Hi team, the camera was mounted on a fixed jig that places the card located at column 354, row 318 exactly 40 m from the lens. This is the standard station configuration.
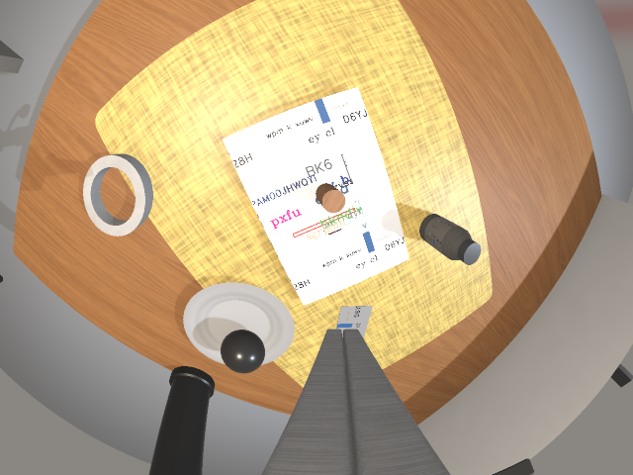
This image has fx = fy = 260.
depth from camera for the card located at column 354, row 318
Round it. About 40 cm, going by the photo. Is 40 m a typo?
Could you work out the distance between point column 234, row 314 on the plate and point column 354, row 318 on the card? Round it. about 19 cm
